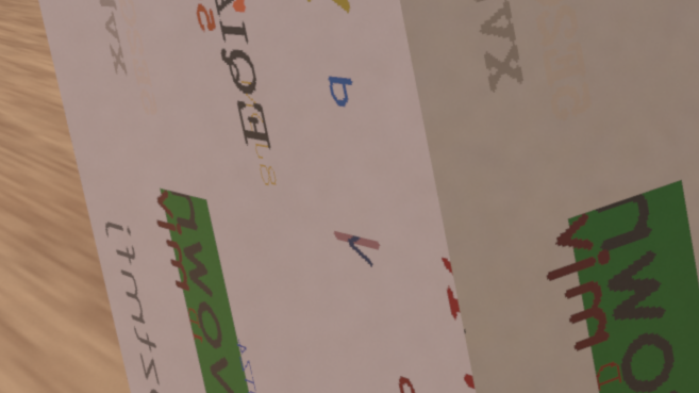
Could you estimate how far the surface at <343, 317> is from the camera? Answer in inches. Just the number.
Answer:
8.5
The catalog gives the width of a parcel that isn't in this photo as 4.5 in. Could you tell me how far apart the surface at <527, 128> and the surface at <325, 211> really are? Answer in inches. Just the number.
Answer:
1
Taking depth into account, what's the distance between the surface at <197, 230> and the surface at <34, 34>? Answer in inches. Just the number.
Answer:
30.8
